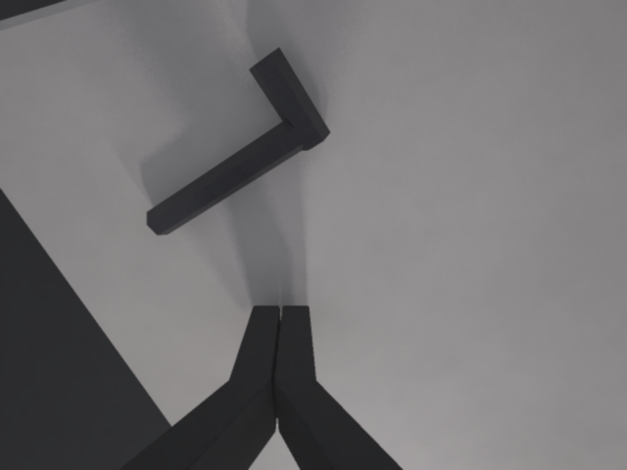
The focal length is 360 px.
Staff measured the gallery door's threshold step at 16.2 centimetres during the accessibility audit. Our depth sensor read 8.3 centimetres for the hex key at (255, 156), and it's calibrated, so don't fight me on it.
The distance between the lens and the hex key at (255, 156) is 8.3 centimetres.
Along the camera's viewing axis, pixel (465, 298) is 11.2 centimetres out.
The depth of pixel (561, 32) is 7.6 centimetres.
